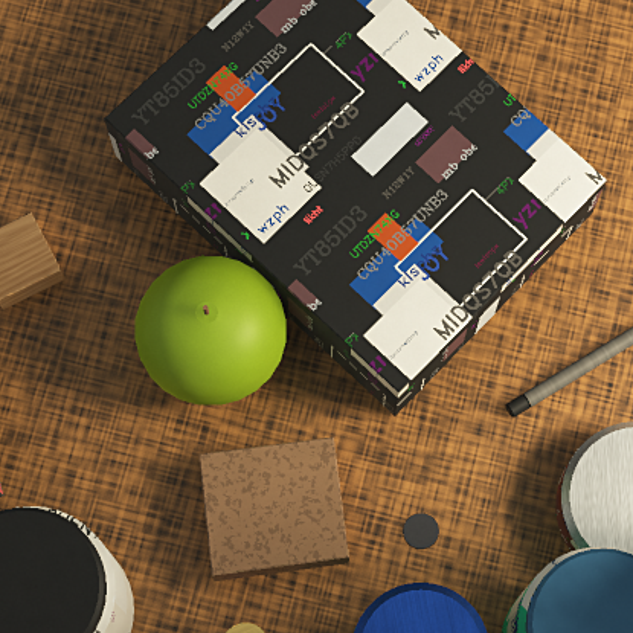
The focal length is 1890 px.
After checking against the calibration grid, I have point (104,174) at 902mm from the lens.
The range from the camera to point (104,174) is 902mm.
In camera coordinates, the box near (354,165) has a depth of 849mm.
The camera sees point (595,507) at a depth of 830mm.
